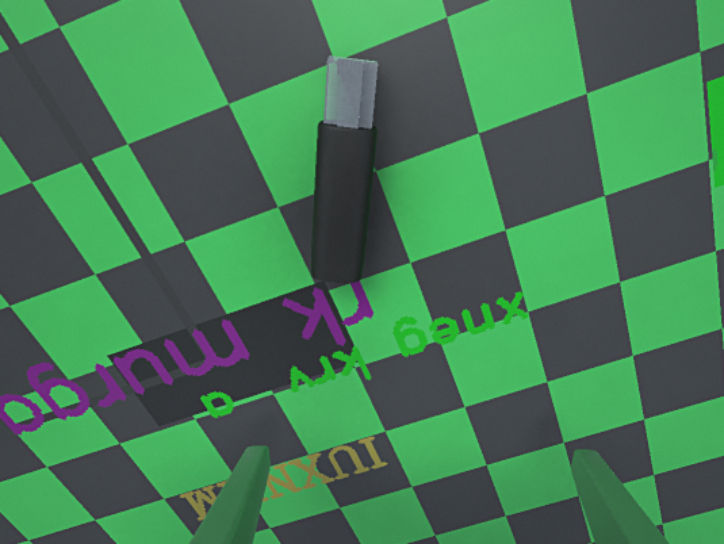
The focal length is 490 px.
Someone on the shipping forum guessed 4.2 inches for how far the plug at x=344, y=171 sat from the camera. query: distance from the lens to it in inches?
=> ~4.8 inches
